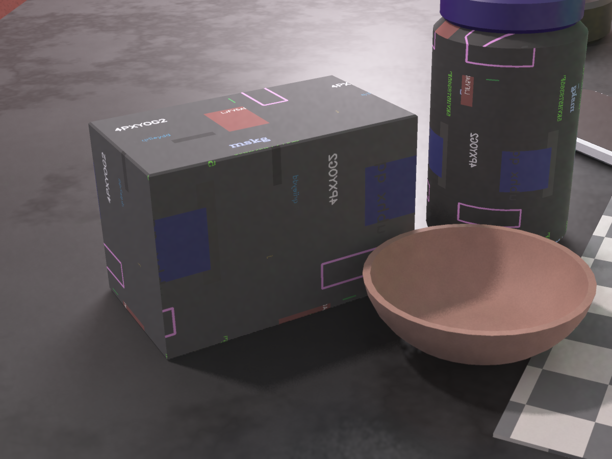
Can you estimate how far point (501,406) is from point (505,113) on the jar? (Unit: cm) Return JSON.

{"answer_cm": 13}

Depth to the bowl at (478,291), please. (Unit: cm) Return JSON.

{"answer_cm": 41}

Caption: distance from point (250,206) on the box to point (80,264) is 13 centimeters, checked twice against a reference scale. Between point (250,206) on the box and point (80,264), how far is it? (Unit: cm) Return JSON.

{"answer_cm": 13}

